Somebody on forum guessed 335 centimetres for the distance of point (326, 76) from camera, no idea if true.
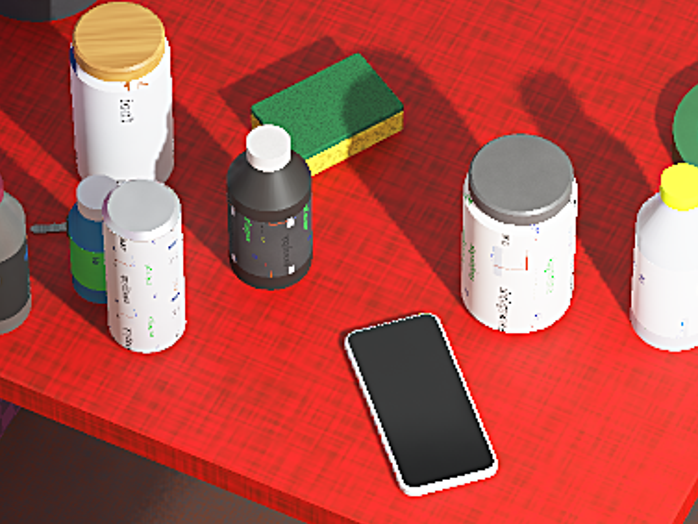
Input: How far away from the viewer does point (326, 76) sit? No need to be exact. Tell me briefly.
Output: The camera is 384 centimetres from point (326, 76).
